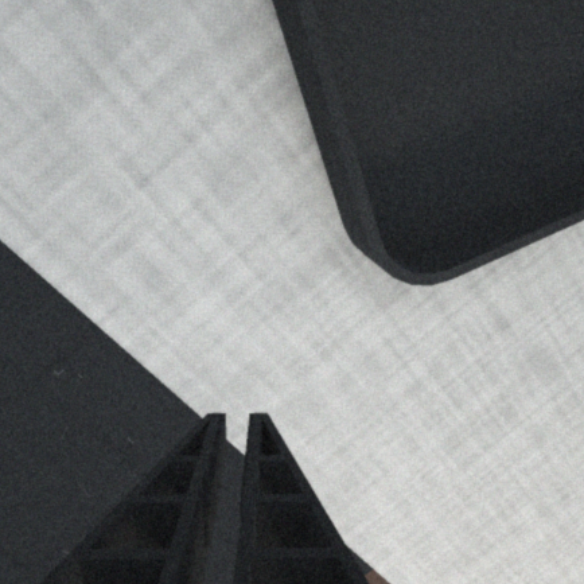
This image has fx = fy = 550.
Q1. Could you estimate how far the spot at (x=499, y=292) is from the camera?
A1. 0.217 meters

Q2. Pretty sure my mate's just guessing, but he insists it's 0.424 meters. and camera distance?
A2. 0.217 meters

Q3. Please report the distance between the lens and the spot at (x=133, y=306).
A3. 0.18 meters

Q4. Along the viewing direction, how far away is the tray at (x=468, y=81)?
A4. 0.179 meters

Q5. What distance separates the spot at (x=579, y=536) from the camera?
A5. 0.288 meters

